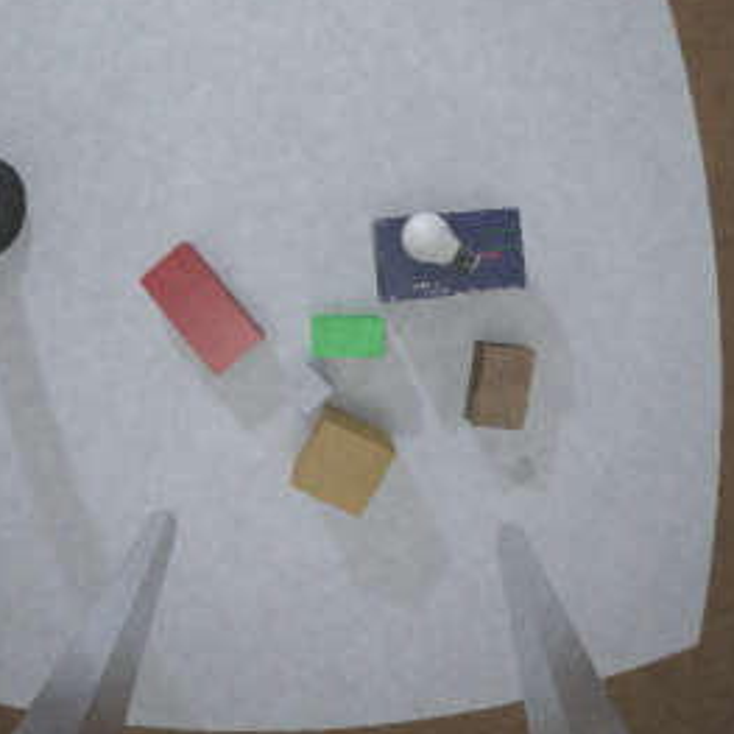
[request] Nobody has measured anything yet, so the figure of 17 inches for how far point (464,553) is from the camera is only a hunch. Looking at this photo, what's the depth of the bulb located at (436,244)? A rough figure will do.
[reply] ~14 inches
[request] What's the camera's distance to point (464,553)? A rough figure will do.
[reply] ~19 inches
